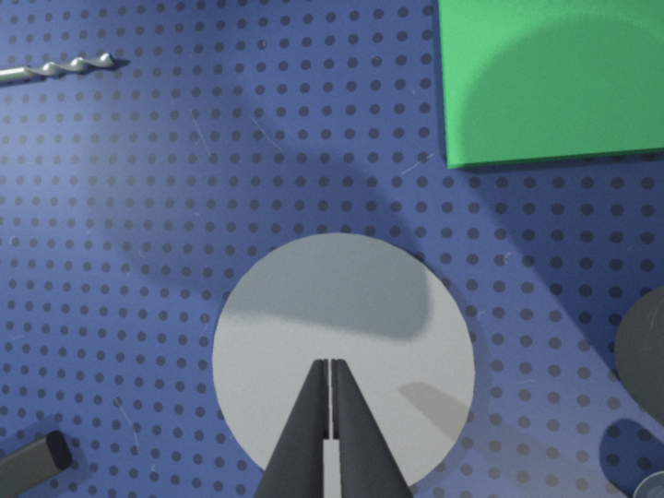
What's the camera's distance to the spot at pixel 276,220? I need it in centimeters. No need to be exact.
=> 16 centimeters
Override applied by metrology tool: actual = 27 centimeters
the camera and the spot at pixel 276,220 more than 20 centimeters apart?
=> yes
